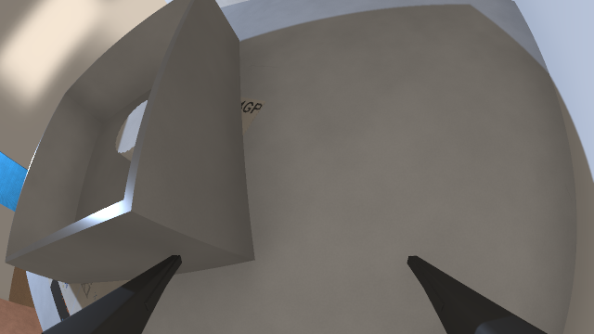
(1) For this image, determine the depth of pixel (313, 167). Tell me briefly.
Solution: Around 14.2 cm.
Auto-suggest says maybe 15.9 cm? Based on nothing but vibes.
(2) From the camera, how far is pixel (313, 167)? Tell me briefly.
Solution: Estimated at 14.2 cm.
